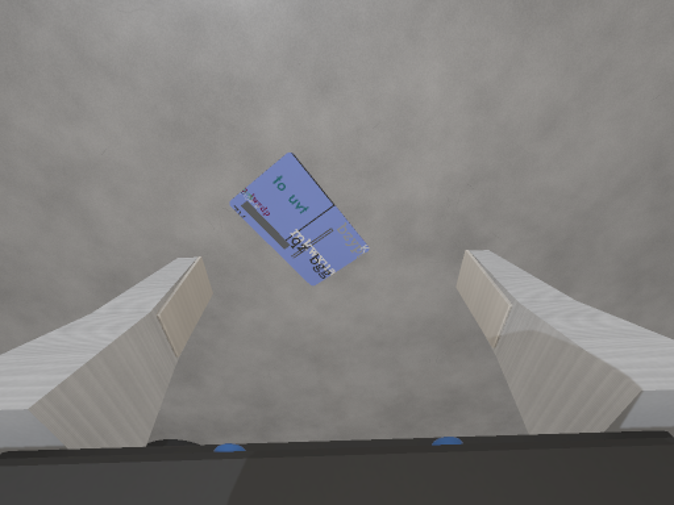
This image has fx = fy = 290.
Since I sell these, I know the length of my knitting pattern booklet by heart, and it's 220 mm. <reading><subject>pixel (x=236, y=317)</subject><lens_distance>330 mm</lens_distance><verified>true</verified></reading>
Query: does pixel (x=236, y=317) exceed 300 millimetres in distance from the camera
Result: Yes.
